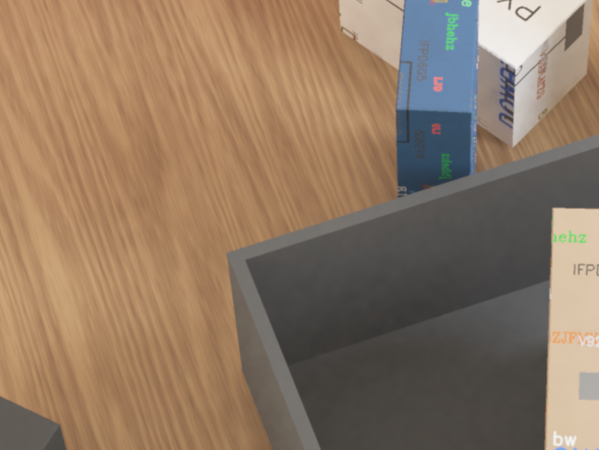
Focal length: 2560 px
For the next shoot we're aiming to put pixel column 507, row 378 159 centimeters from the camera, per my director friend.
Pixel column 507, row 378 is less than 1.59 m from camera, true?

yes

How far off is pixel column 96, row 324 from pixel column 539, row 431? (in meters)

0.25 m

